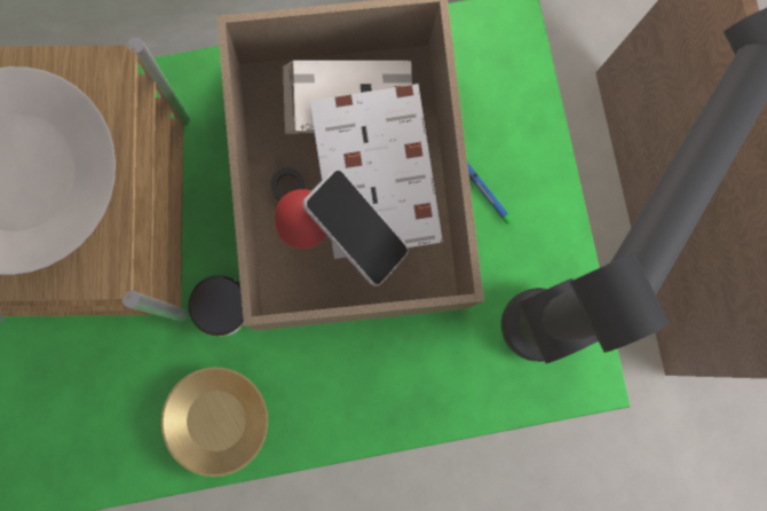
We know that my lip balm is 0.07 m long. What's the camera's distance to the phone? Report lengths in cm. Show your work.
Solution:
Real span ≈ 14.8 cm
Endpoints: (318, 185), (393, 269)
Apparent span = √((393 - 318)² + (269 - 185)²) = 113 px
Focal length ≈ 1200 px
Distance = focal length · real span / apparent span = 1200 · 14.8 / 113 = 157.2 cm
